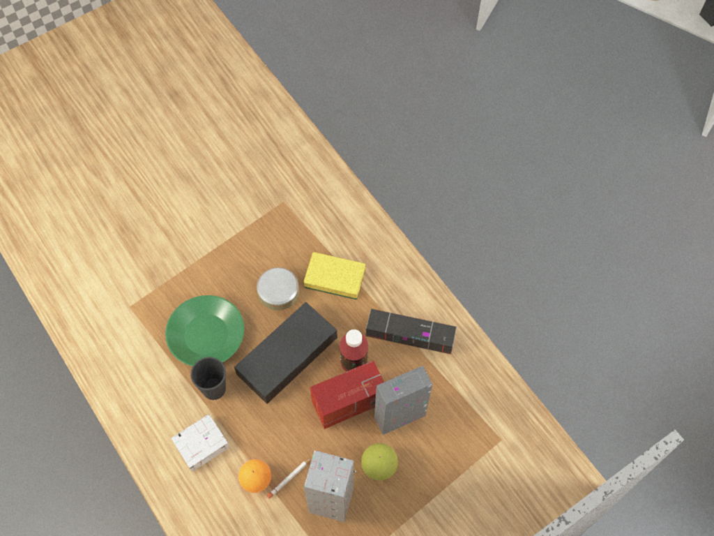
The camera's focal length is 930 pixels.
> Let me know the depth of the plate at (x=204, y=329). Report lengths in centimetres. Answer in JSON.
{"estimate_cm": 188}
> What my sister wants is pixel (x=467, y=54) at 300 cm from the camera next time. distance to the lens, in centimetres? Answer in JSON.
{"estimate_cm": 298}
